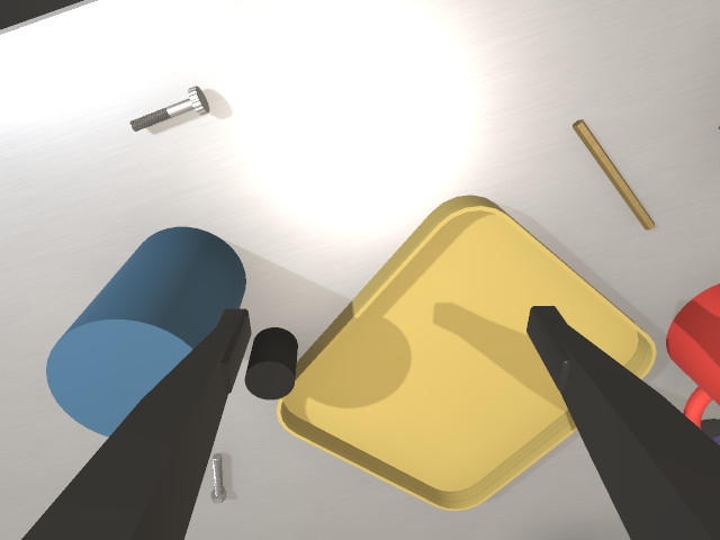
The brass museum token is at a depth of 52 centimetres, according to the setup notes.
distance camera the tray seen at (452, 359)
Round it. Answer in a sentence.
The tray seen at (452, 359) is at a depth of 29 centimetres.
